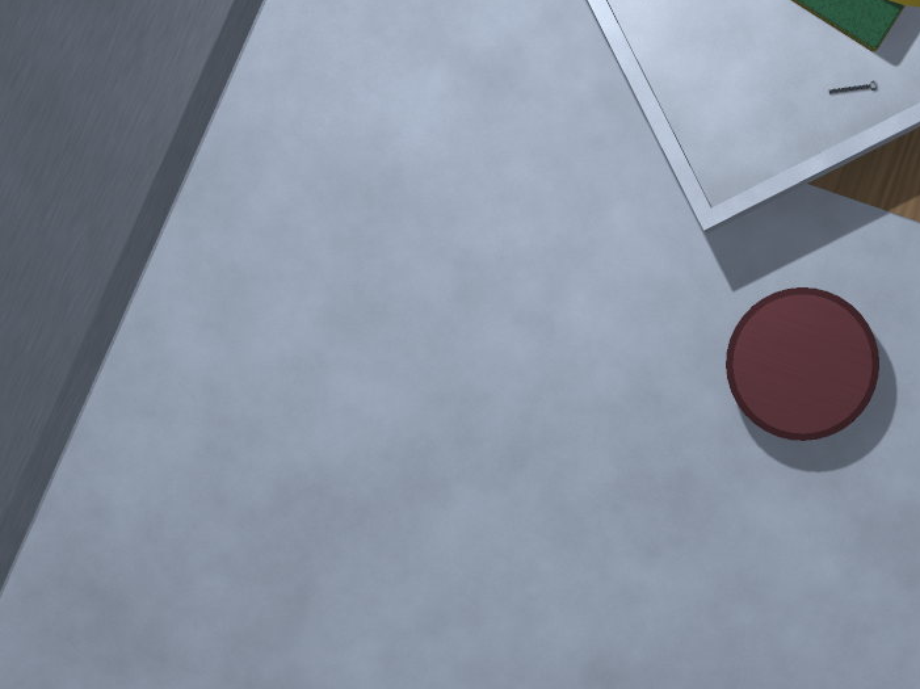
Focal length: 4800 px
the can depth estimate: 265 cm
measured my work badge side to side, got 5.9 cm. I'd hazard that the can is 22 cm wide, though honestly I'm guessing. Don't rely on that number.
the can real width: 8 cm
